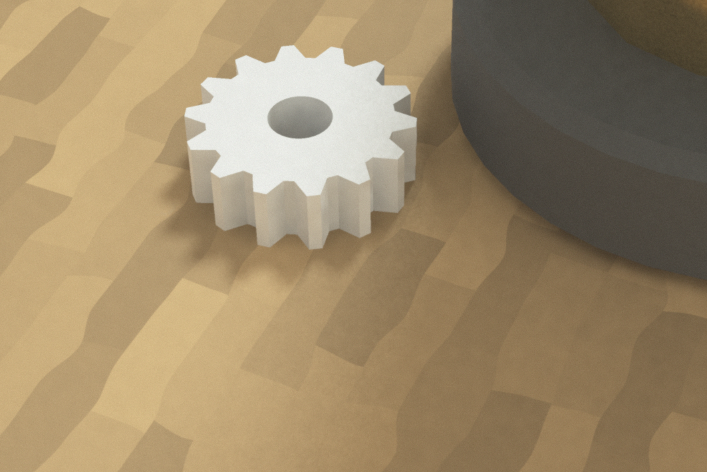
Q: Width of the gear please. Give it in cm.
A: 5.2 cm
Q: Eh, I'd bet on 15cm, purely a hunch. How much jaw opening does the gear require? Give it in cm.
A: 5.2 cm
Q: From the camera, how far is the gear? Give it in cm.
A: 38.5 cm
